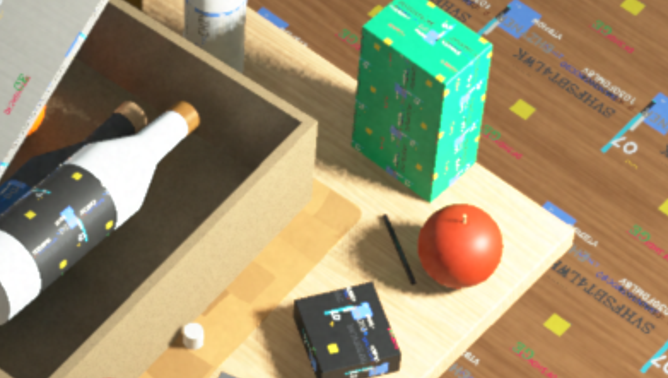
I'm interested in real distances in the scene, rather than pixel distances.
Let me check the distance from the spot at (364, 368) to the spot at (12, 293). approx. 0.34 m
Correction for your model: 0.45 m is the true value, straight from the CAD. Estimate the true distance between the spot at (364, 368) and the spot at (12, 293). 0.45 m
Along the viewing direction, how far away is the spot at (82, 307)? approx. 3.69 m
